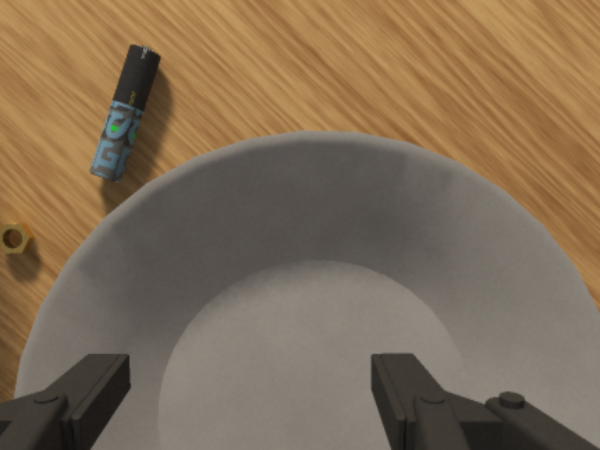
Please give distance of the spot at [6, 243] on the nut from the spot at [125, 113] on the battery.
60 millimeters
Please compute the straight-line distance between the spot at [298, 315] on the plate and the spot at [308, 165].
52 millimeters
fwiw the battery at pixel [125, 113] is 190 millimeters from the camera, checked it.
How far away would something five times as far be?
950 millimeters
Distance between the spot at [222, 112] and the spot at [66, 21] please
61 millimeters
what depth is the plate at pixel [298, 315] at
202 millimeters
